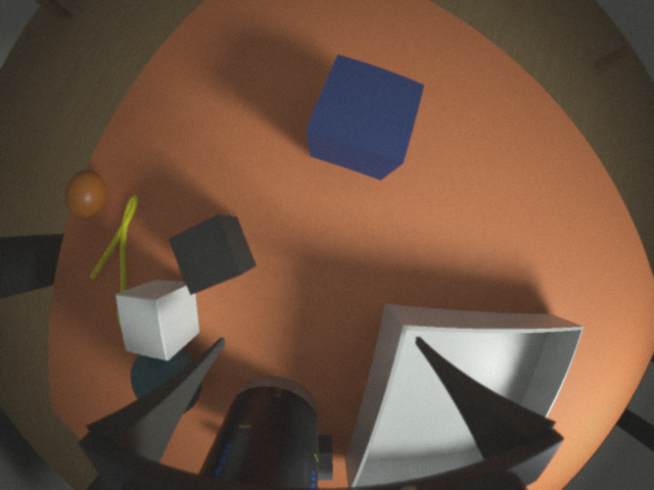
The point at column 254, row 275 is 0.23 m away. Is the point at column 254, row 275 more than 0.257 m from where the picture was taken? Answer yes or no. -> no
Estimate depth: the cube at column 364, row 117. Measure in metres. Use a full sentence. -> The camera is separated from the cube at column 364, row 117 by 0.158 m.
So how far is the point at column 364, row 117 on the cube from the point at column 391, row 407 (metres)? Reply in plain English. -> Straight-line distance, the point at column 364, row 117 on the cube to the point at column 391, row 407: 0.276 m.
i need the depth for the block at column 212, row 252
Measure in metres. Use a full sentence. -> The scene depth at the block at column 212, row 252 is 0.18 m.
